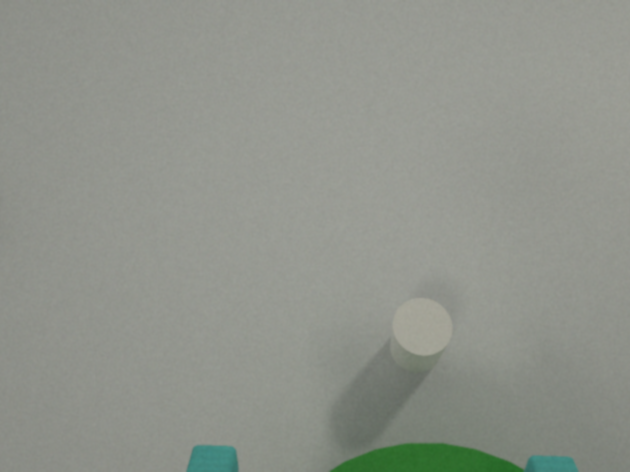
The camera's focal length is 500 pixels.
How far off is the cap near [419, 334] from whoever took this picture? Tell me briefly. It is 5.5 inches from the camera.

It's 5.5 inches away.

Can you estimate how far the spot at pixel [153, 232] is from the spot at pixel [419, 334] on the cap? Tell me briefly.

I get 4.3 inches.

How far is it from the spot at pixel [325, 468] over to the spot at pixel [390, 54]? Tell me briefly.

Straight line: 6.6 inches.

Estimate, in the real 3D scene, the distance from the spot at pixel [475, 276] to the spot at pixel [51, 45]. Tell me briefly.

8.8 inches

